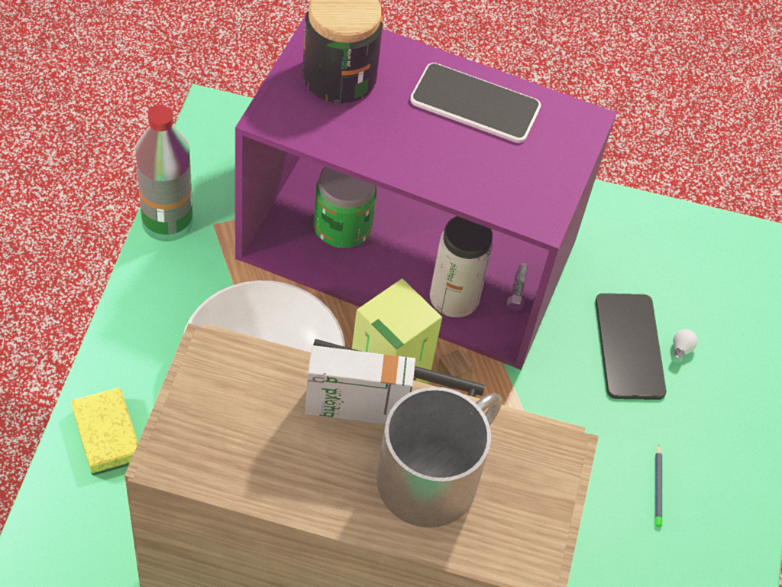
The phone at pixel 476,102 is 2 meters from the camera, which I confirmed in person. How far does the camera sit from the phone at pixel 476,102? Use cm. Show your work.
Distance = 200.0 cm (as stated)
There's nothing to calculate: the depth is 200.0 cm.
